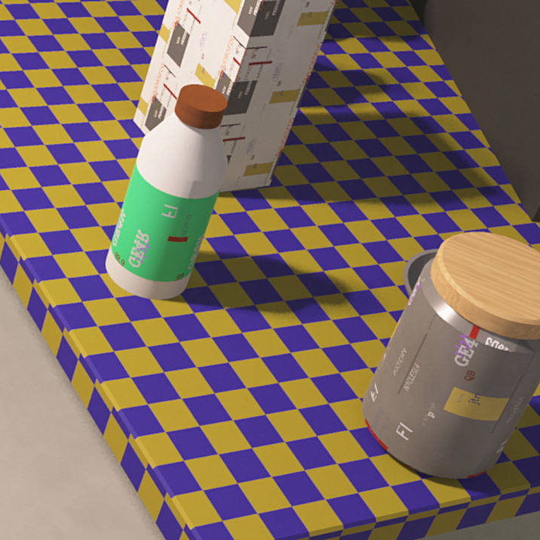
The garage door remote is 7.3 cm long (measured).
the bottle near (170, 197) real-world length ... 14.5 cm
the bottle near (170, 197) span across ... 5.4 cm
